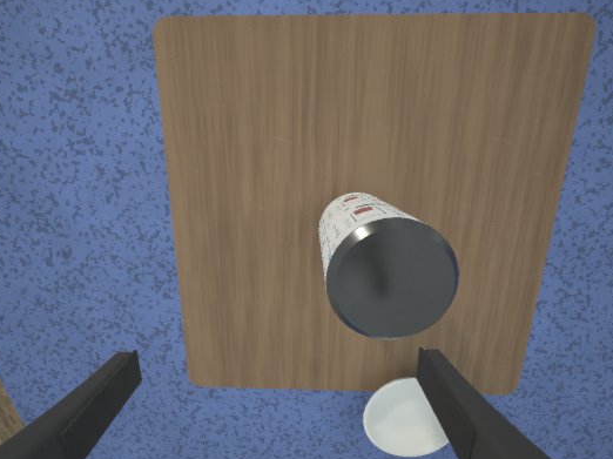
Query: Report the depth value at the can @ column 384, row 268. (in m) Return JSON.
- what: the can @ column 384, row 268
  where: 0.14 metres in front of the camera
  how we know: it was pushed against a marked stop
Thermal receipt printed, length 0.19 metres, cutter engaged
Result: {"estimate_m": 0.14}
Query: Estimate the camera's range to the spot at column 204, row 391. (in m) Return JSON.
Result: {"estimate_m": 0.312}
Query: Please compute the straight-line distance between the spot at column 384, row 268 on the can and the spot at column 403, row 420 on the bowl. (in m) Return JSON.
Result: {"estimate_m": 0.267}
